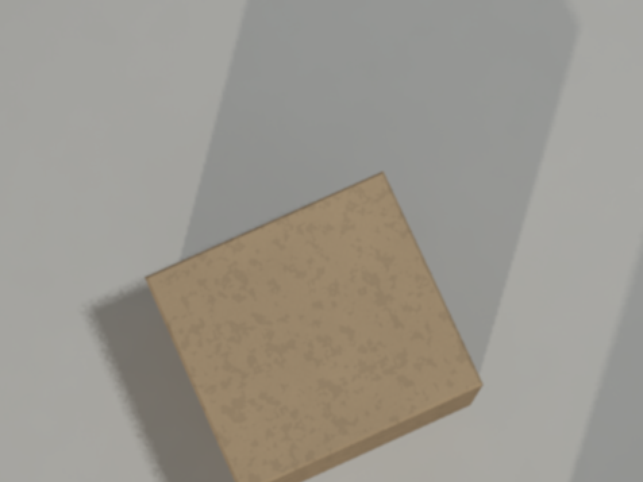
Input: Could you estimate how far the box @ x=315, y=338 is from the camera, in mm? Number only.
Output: 483
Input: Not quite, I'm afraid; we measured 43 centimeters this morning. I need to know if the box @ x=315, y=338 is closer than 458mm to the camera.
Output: yes
